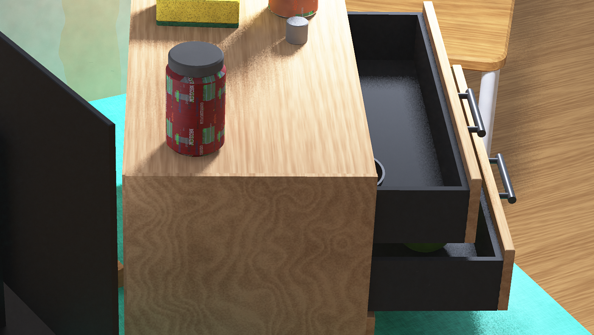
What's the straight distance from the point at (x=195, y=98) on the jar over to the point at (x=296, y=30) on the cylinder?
1 foot
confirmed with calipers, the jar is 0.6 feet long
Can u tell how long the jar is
0.6 feet
